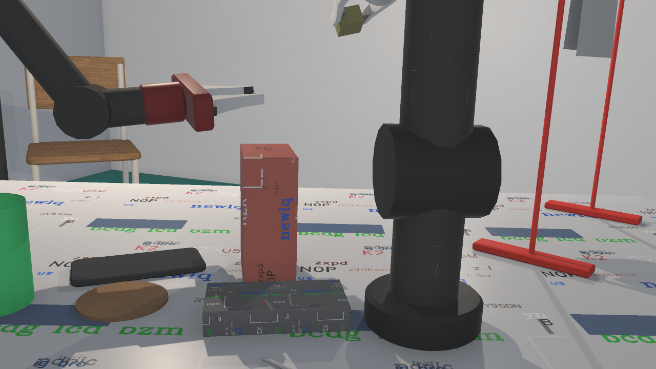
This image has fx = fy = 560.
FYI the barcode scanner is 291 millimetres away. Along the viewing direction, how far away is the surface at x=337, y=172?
approx. 3602 millimetres
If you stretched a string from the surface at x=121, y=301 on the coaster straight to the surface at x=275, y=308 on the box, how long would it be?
approx. 180 millimetres
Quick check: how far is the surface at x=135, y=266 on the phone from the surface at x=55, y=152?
approx. 1874 millimetres
